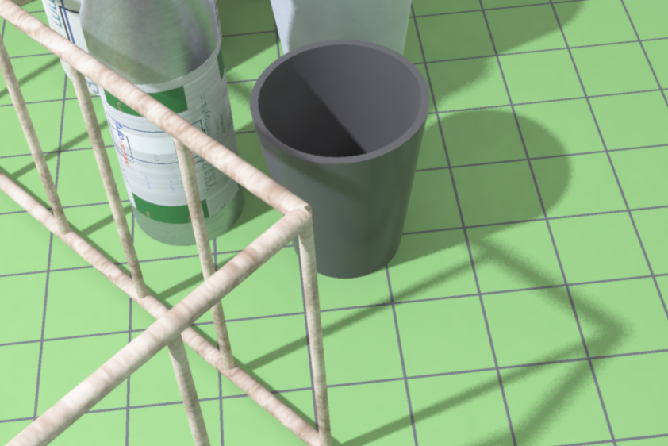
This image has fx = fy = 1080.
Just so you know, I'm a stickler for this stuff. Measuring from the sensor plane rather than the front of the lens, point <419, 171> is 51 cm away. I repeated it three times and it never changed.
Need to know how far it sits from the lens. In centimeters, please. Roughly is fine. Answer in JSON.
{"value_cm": 51}
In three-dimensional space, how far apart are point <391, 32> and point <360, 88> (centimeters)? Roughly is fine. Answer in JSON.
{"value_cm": 6}
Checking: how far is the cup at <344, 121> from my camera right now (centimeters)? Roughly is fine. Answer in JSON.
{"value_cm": 47}
